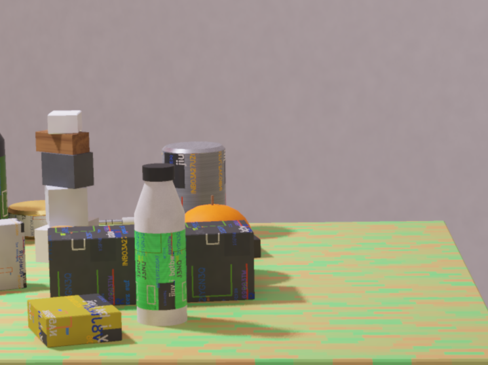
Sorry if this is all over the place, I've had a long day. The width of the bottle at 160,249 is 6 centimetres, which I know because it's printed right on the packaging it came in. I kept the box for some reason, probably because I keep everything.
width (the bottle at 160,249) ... 6 centimetres.
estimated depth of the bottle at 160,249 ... 200 centimetres.
